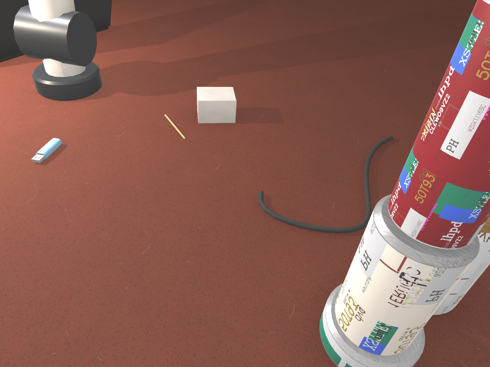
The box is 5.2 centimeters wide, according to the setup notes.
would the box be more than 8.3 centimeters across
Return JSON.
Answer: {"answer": false}
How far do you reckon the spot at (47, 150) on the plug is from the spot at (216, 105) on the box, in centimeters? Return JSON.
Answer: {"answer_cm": 21.3}
